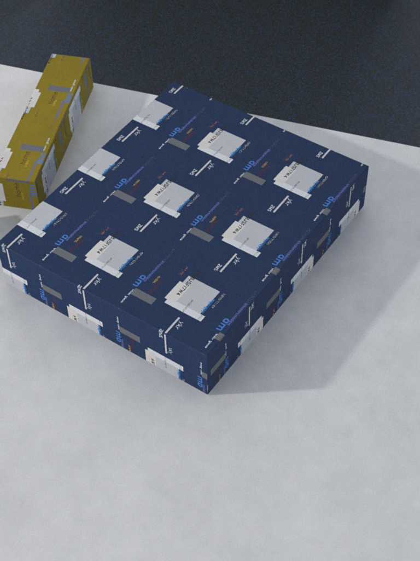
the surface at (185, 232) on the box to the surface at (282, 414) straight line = 7.3 inches.
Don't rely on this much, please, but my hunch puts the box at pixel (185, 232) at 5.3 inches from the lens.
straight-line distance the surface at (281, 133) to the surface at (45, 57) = 63.7 inches.
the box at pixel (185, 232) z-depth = 38 inches.
